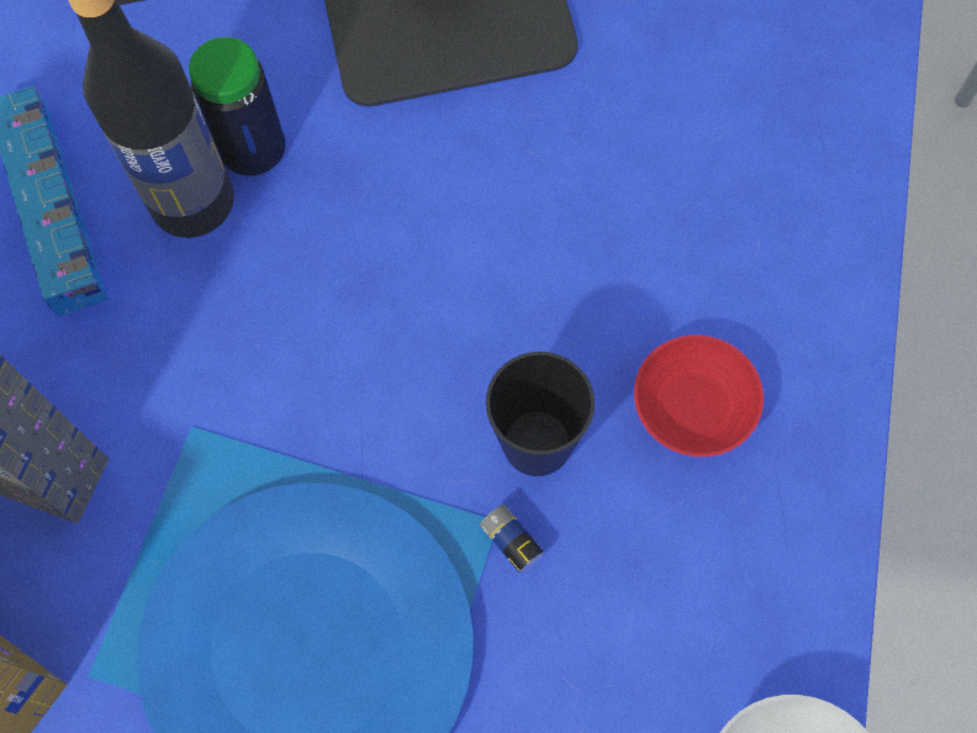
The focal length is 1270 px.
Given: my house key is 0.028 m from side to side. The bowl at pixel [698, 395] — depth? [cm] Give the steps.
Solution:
Physical size ≈ 10.4 cm
Edge pixels: (634, 396), (762, 396)
Apparent size = 762 − 634 = 128 px
Depth = focal length × physical size ÷ apparent size = 1270 × 10.4 ÷ 128 = 103.2 cm
